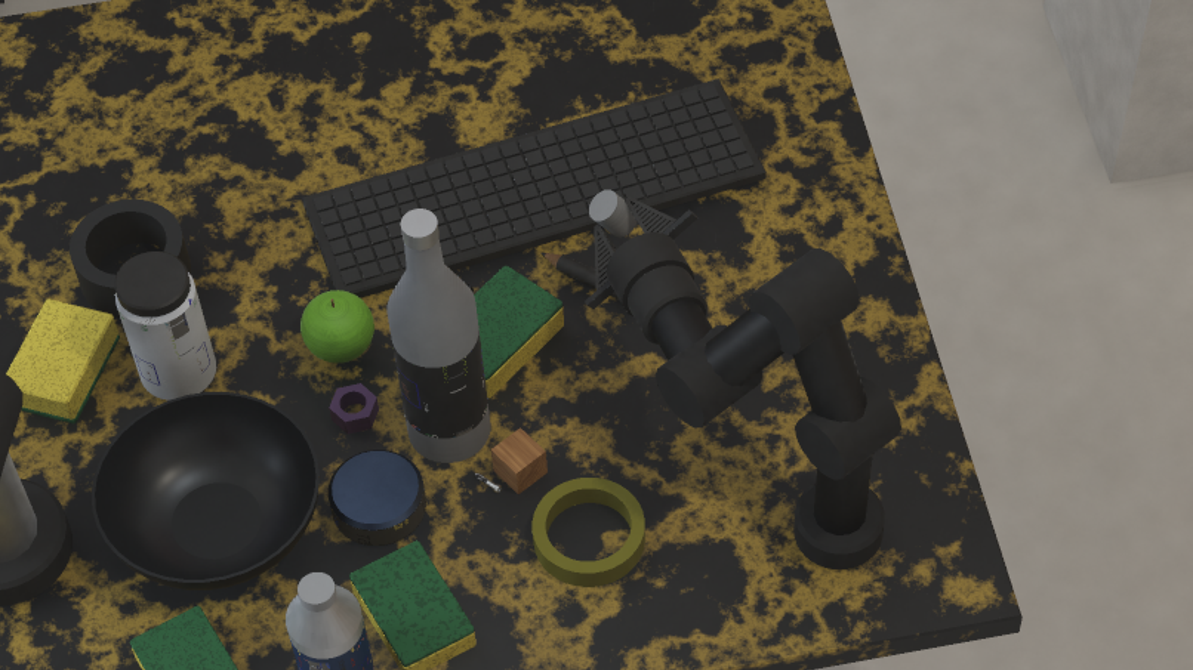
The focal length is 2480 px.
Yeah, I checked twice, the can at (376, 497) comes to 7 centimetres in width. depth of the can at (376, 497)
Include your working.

True span = 7.0 cm (given)
Opposite edges: (329, 497), (425, 497)
Apparent span = 425 - 329 = 96 px
Distance from the camera = focal length * true span / apparent span = 2480 * 7.0 / 96 = 180.8 cm
